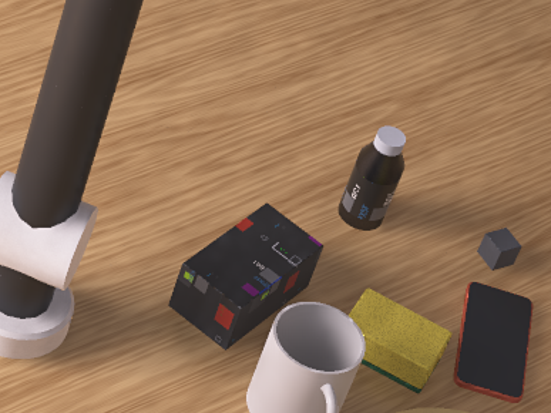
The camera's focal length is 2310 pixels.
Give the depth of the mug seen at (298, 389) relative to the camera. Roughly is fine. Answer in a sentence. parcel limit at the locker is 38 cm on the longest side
The mug seen at (298, 389) sits about 211 cm away.
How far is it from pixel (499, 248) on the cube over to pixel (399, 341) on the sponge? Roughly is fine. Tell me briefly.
Approximately 20 cm.
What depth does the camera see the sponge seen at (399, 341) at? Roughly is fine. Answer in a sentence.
It's 224 cm away.
